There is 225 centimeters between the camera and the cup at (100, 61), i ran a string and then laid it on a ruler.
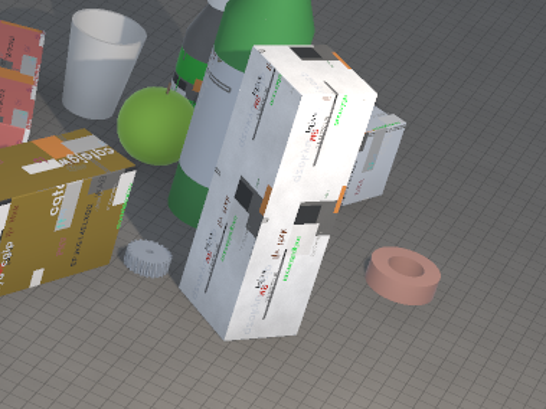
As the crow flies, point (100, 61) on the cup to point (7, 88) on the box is 9 centimeters.
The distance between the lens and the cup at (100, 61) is 225 centimeters.
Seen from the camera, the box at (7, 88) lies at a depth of 221 centimeters.
